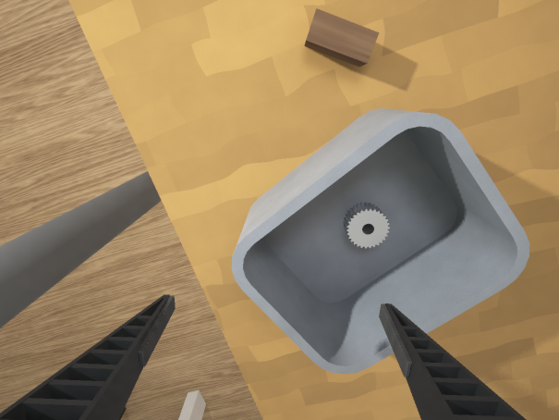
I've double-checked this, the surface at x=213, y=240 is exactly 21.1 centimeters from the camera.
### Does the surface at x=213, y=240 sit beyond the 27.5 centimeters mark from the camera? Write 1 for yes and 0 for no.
0

